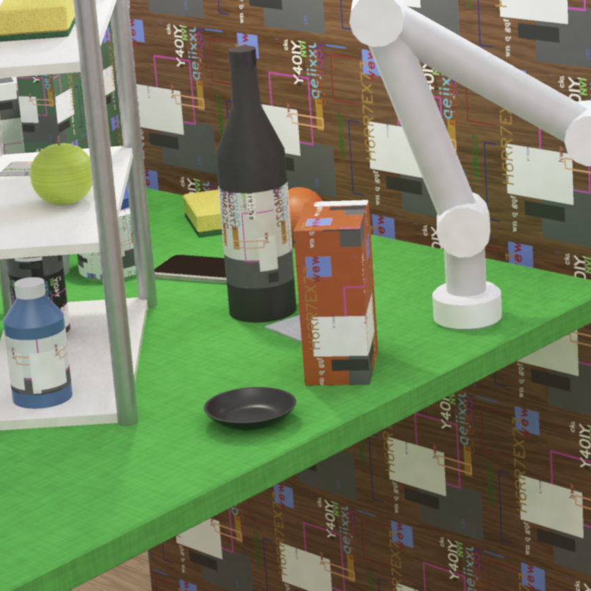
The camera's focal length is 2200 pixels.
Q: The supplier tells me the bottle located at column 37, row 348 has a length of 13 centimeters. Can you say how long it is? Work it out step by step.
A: Actual size ≈ 13.0 cm (your figure)
No estimate is needed, so the answer is 13.0 cm.
